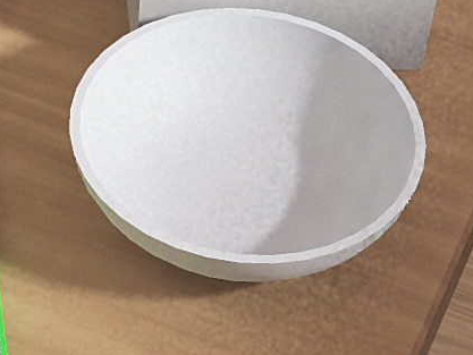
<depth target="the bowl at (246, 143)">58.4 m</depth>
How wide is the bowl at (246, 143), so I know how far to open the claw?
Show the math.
58.4 m can't be right, so I'll go by the picture.
Depth ≈ 58.4 cm
Endpoints: (70, 136), (425, 154)
Span in pixels = √((425 − 70)² + (154 − 136)²) = 355 px
Focal length ≈ 1990 px
Real span = depth × span in pixels ÷ focal length = 58.4 × 355 ÷ 1990 = 10.4 cm
